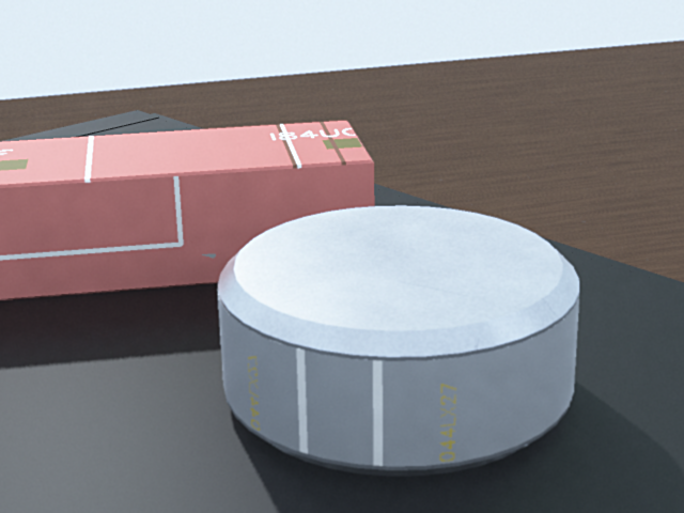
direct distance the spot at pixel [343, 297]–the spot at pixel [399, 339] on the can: 2.2 cm
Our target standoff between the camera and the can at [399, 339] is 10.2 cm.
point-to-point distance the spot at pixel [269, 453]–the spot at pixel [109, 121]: 29.3 cm
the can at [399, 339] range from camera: 25.2 cm
